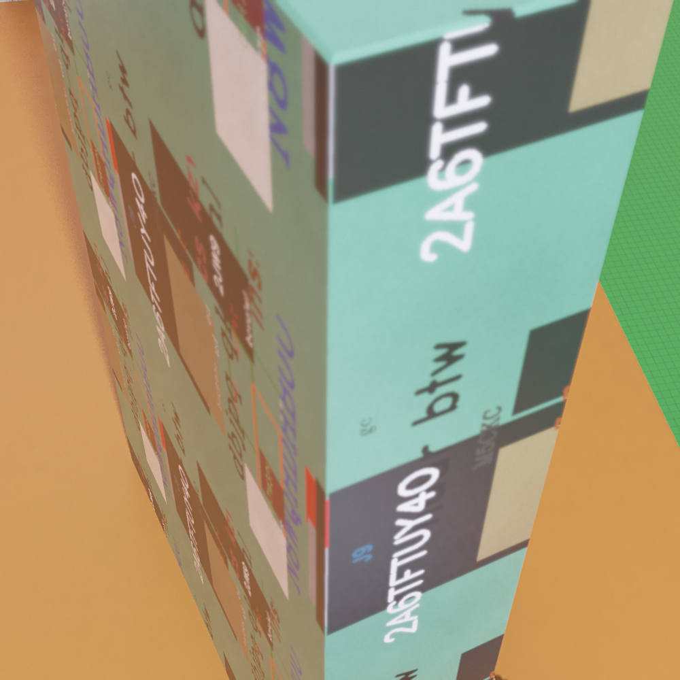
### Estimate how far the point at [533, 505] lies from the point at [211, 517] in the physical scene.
around 11.8 cm

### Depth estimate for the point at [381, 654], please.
around 24 cm

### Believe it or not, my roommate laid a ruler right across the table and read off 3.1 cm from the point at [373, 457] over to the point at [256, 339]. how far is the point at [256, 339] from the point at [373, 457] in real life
3.1 cm

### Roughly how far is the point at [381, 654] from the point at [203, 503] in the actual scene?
around 9.3 cm

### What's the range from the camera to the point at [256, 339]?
around 19.4 cm

